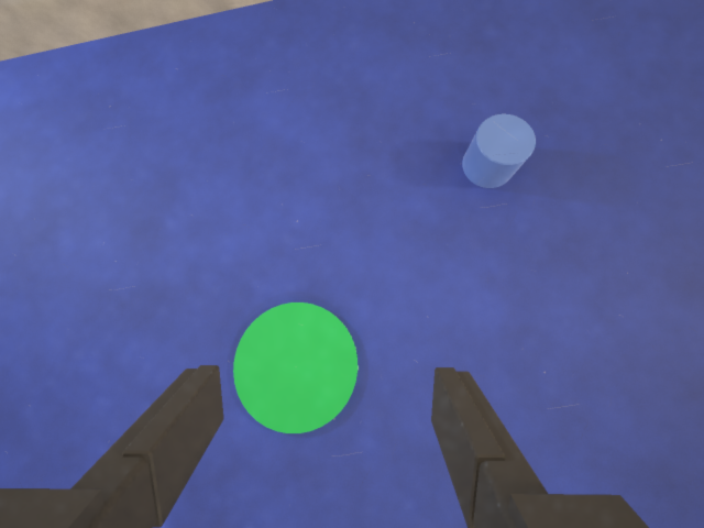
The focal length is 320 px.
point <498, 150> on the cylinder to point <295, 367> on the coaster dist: 0.22 m
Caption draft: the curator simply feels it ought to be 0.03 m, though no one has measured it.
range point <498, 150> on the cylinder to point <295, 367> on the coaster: 0.22 m
